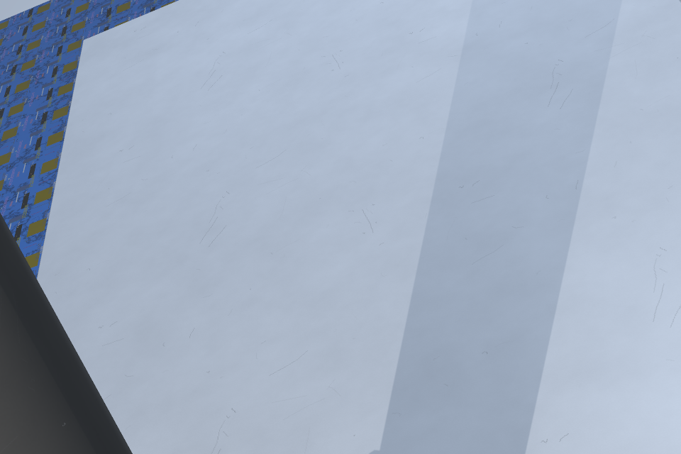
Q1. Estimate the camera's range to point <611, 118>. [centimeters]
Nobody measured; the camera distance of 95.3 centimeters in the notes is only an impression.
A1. Estimated at 109 cm.

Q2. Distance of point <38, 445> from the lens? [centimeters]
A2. That's 42.2 cm.

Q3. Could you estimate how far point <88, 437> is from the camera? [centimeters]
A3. It's about 43.8 cm away.

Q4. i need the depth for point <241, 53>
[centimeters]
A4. Maybe 148.6 cm.

